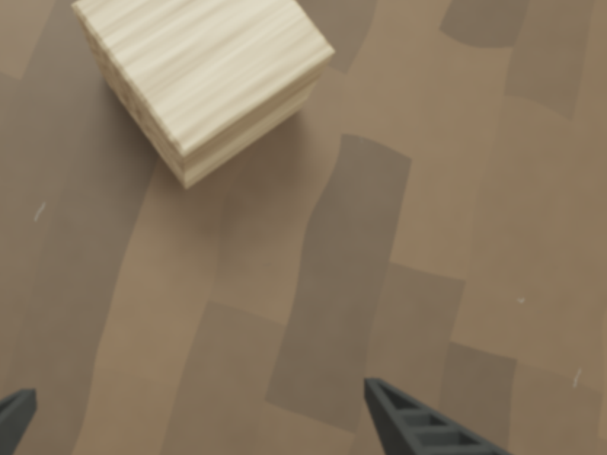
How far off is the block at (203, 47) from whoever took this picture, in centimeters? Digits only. 15
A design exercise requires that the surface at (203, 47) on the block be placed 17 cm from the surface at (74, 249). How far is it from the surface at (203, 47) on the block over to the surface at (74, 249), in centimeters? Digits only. 9
